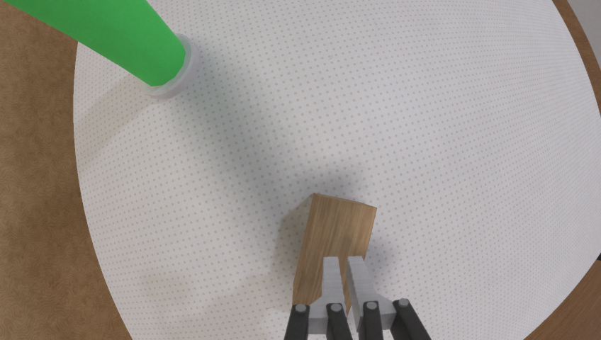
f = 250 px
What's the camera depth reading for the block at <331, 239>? 194 mm
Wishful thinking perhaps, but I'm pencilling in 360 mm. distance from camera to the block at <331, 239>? 194 mm
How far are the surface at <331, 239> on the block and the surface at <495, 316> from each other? 345 mm
